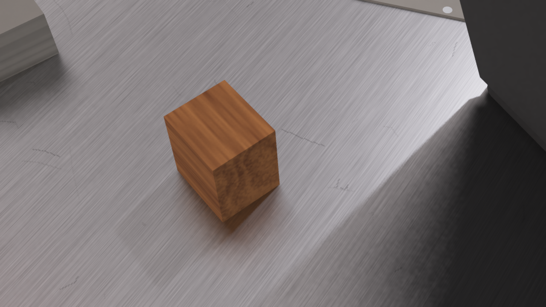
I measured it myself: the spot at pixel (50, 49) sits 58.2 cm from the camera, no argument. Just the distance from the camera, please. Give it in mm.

582 millimeters

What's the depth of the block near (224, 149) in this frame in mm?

461 millimeters

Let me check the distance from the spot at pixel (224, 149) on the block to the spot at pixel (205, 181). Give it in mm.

27 millimeters

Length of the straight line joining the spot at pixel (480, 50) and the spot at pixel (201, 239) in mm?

204 millimeters

